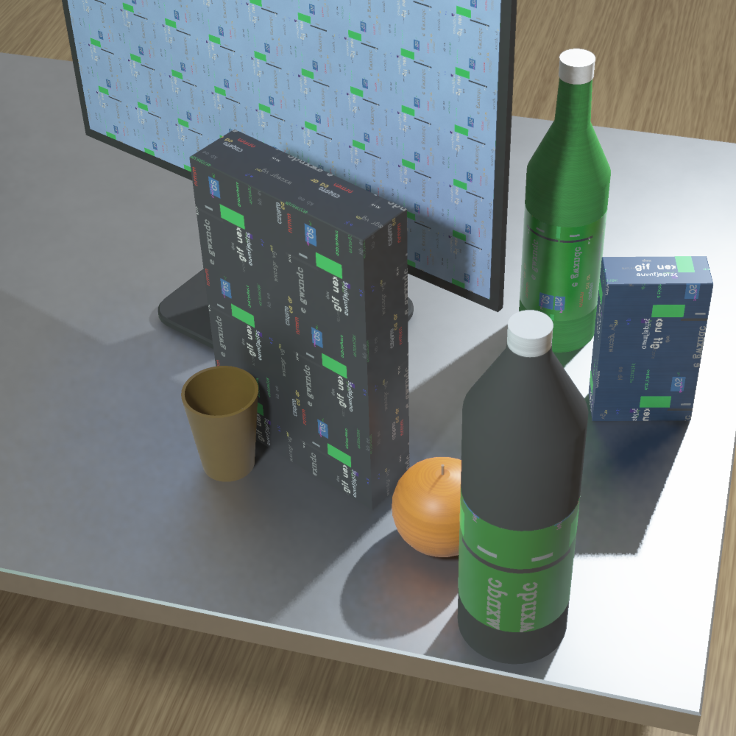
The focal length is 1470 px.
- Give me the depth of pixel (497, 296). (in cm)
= 128
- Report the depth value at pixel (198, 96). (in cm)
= 137
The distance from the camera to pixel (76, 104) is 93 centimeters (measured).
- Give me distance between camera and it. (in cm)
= 93
